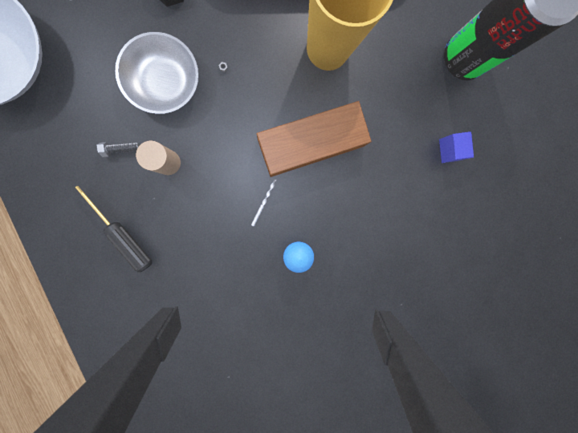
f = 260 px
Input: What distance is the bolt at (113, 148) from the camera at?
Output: about 328 millimetres
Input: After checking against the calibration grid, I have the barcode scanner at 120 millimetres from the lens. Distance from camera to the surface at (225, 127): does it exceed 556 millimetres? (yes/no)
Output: no
